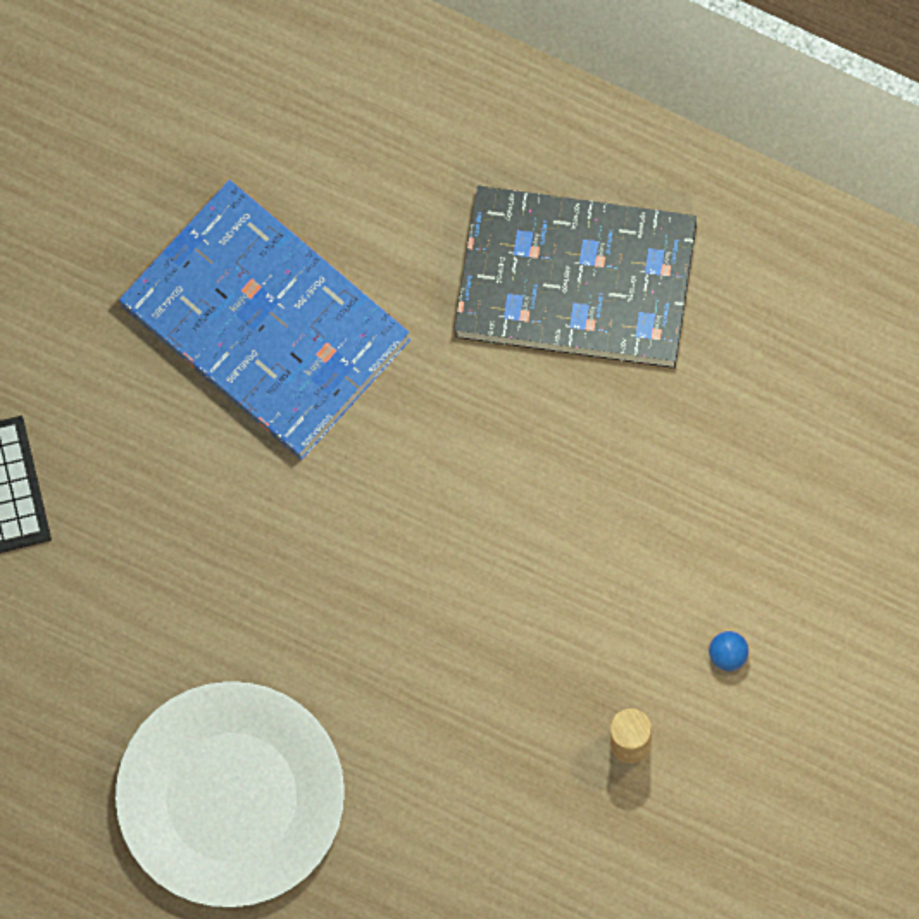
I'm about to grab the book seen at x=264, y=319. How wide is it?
0.17 meters
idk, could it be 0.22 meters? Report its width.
0.17 meters
